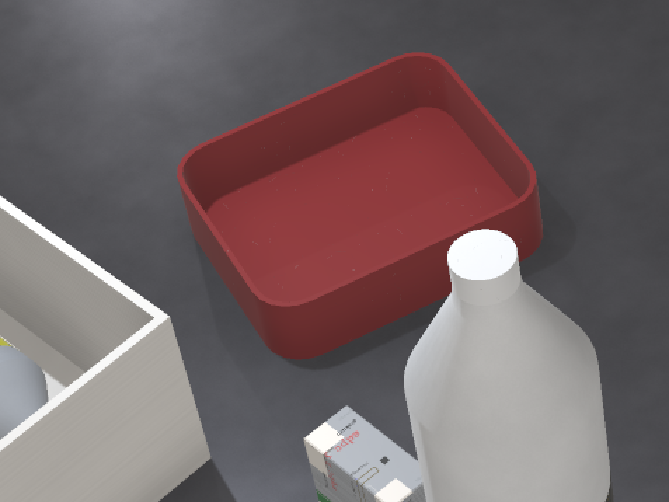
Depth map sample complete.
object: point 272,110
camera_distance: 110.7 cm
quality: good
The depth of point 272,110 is 110.7 cm.
